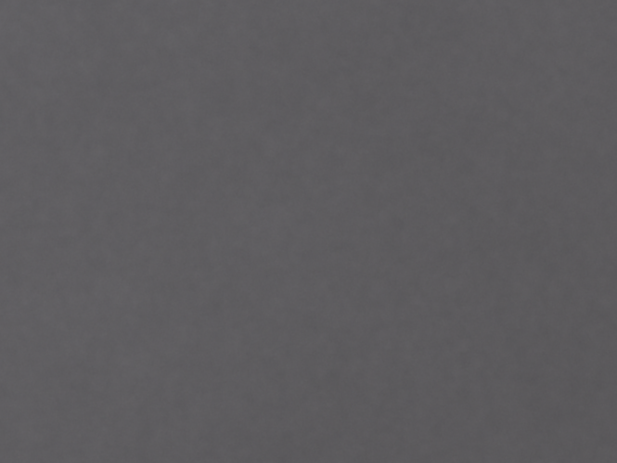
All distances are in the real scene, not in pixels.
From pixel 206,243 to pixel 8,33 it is 75 mm.
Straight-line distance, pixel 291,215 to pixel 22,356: 78 mm.
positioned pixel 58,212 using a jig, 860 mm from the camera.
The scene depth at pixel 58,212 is 860 mm.
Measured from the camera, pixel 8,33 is 846 mm away.
